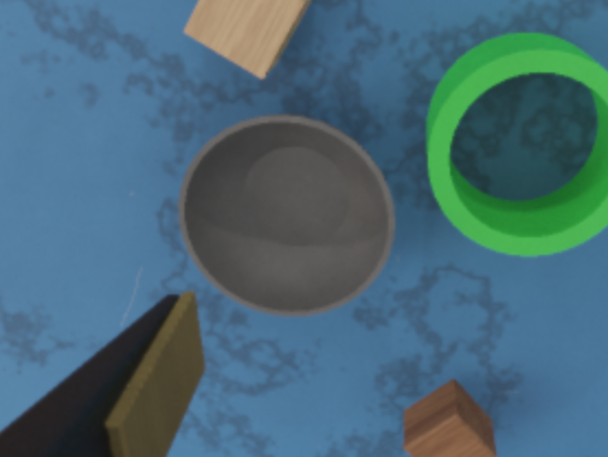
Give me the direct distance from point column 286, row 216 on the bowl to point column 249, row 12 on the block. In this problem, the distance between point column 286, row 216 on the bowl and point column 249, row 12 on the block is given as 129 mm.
129 mm

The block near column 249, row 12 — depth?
about 380 mm

